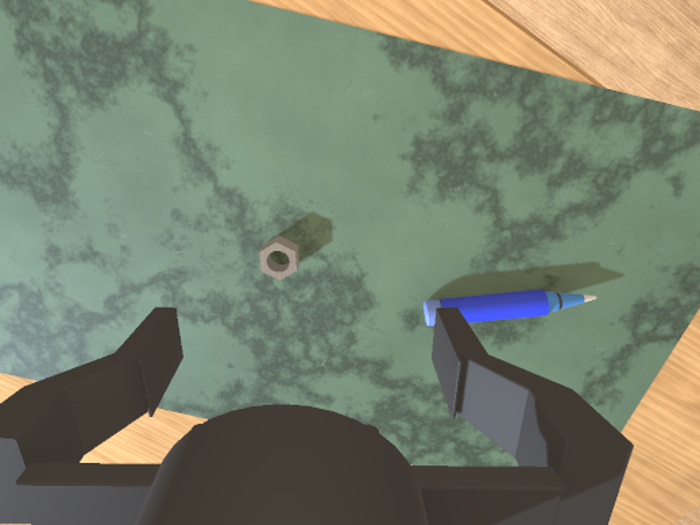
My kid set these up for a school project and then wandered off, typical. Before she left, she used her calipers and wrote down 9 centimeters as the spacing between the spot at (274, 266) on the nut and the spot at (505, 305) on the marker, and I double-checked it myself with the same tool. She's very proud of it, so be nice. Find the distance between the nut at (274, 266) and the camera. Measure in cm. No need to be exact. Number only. 17
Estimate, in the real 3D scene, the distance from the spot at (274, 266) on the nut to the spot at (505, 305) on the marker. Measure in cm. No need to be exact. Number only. 9
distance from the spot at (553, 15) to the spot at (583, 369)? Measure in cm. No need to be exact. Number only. 50
